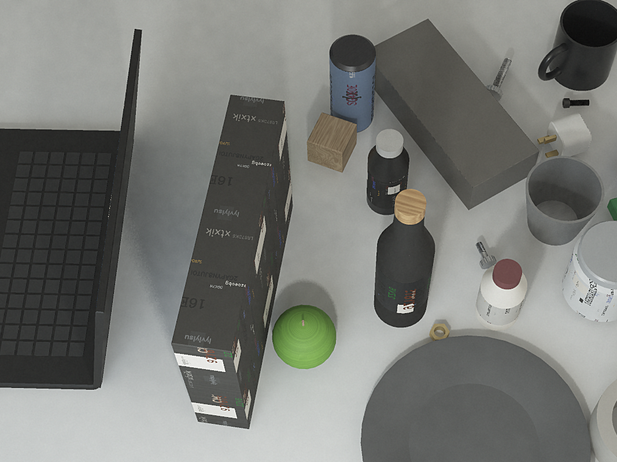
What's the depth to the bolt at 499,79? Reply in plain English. Relative to the camera, the bolt at 499,79 sits at a depth of 141.8 centimeters.
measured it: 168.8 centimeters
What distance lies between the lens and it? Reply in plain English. The camera is separated from the bolt at 499,79 by 168.8 centimeters.
